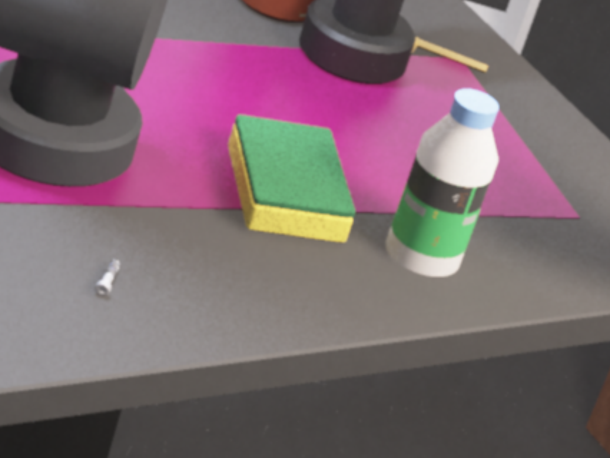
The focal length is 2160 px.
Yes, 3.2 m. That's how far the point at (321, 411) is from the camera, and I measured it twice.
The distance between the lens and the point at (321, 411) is 3.2 m.
